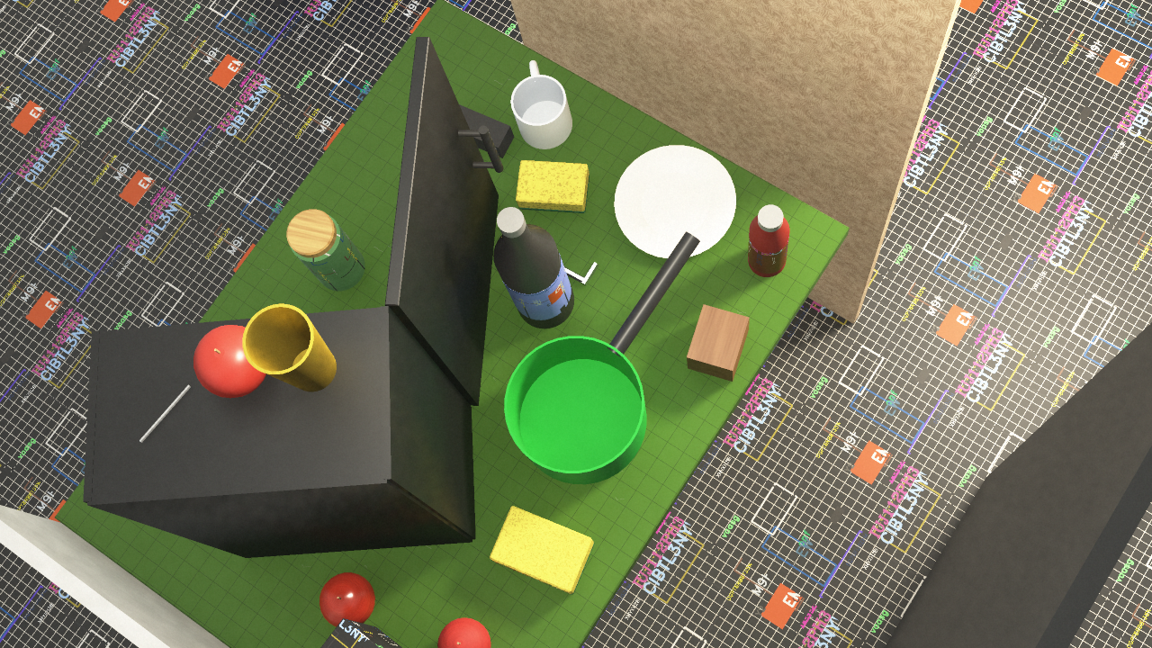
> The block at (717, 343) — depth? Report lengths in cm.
Roughly 167 cm.
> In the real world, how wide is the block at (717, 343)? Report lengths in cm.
I'd say 6 cm.
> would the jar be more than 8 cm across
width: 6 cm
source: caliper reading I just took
no
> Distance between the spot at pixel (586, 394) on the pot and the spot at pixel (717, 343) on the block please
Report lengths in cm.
18 cm
